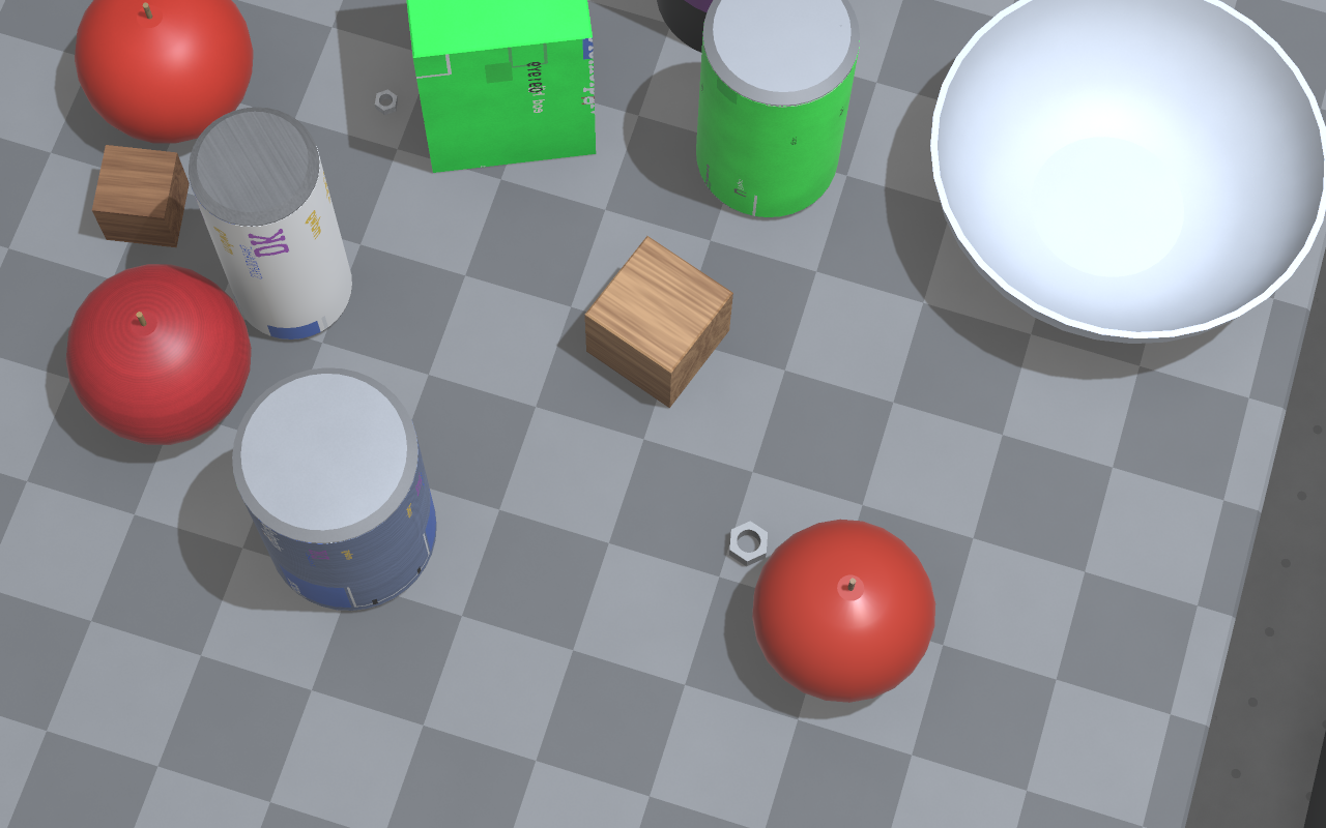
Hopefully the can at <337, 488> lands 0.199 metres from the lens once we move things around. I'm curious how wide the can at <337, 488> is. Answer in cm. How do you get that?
Depth ≈ 98.2 cm
Endpoints: (257, 527), (420, 449)
Size in the image = √((420 − 257)² + (527 − 449)²) = 181 px
Focal length ≈ 2470 px
Actual size = depth × size in the image / focal length = 98.2 × 181 / 2470 = 7.2 cm
